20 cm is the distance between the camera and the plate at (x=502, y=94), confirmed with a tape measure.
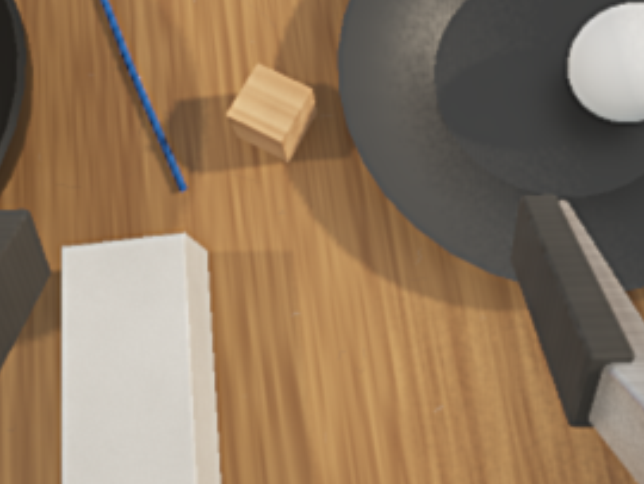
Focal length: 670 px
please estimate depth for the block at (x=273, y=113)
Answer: 18.8 cm.
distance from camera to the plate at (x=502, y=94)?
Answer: 20 cm.
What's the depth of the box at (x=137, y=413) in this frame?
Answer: 16.5 cm.
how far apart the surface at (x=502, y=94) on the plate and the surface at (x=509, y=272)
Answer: 5.8 cm.
